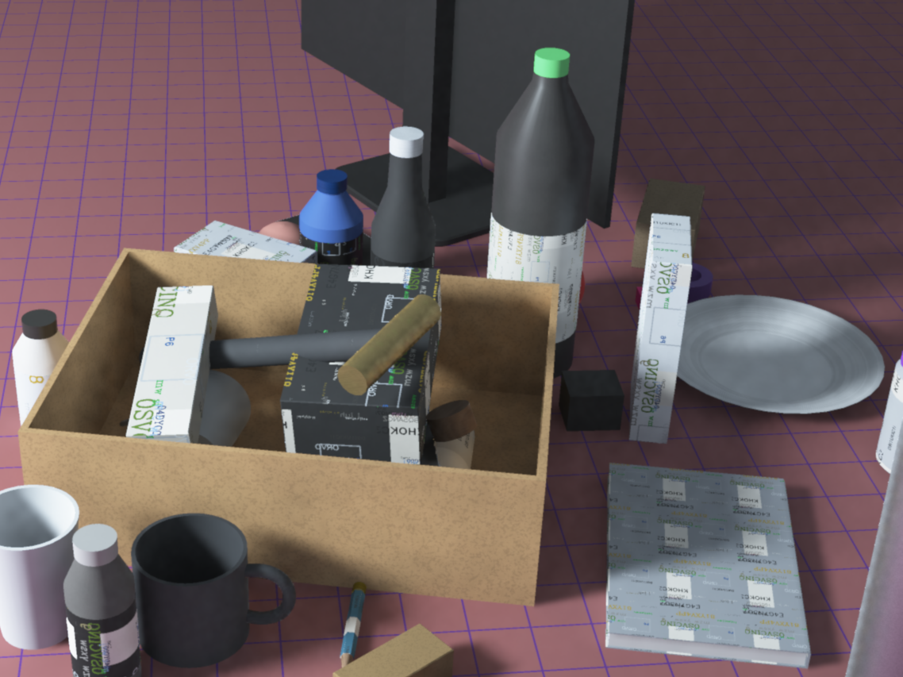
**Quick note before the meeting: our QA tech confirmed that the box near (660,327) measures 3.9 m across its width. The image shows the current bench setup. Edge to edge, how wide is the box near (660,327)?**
3.9 m can't be right. It looks like about 3.9 cm.

